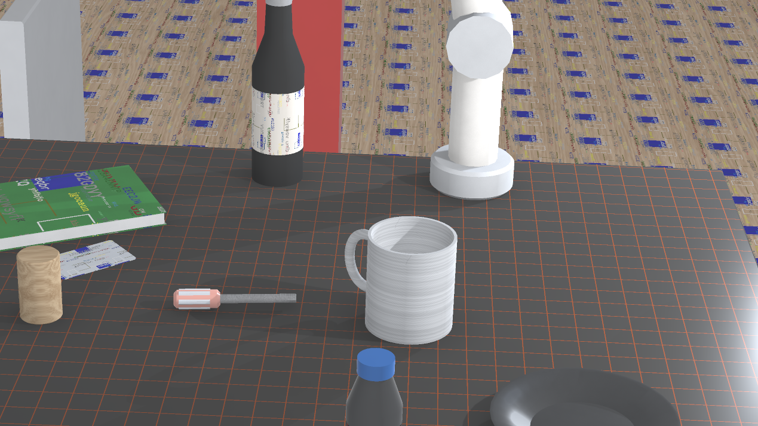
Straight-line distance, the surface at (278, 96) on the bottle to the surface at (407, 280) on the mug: 0.39 m.
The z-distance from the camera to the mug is 1.6 m.
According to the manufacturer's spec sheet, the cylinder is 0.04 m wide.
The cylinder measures 0.04 m across.
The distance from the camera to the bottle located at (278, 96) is 1.92 m.
